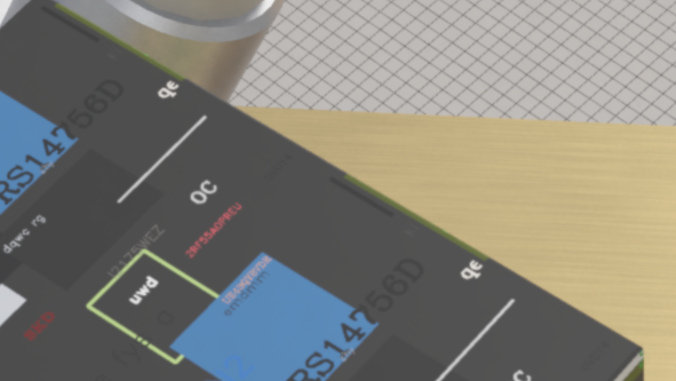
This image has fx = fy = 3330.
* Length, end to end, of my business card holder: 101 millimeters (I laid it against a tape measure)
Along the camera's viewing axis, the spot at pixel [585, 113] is 2595 millimeters out.
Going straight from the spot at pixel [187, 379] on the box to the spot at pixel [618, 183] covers 134 millimeters.
